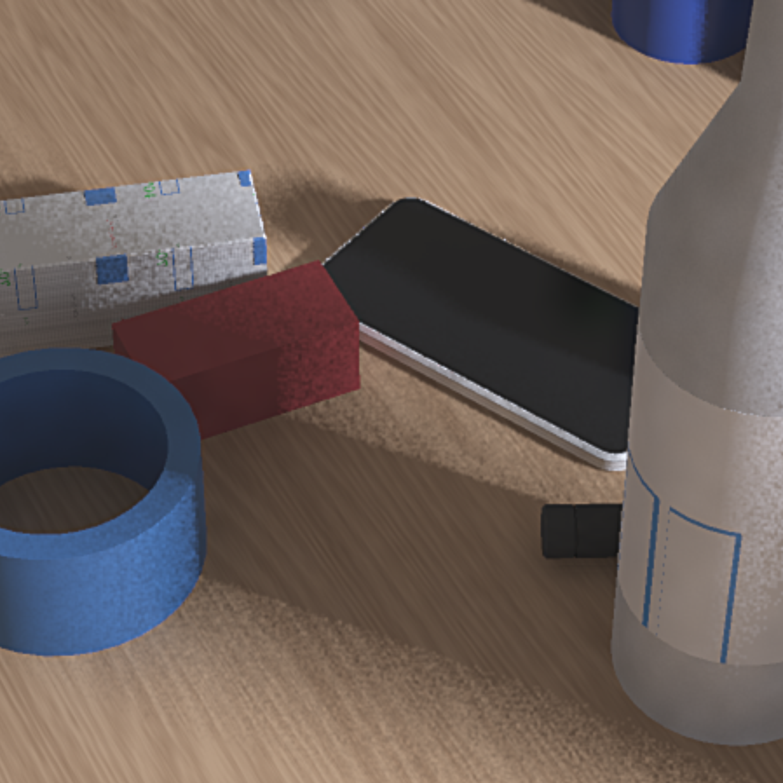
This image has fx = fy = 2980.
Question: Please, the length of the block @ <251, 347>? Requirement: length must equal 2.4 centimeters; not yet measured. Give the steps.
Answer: Depth ≈ 103.8 cm
Edges: (165, 378), (355, 320)
Span in pixels = √((355 - 165)² + (378 - 320)²) = 199 px
Actual span = depth · span in pixels / focal length = 103.8 · 199 / 2980 = 6.9 cm
